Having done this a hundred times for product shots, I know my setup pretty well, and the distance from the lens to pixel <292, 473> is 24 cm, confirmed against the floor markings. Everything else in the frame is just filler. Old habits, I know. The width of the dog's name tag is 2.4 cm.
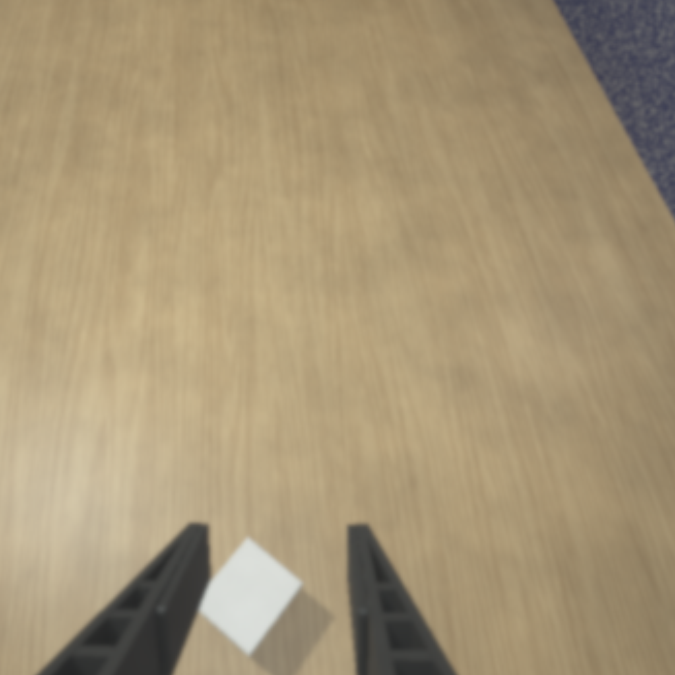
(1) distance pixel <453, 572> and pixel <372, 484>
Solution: roughly 5.4 cm
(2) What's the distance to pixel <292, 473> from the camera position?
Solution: 24 cm
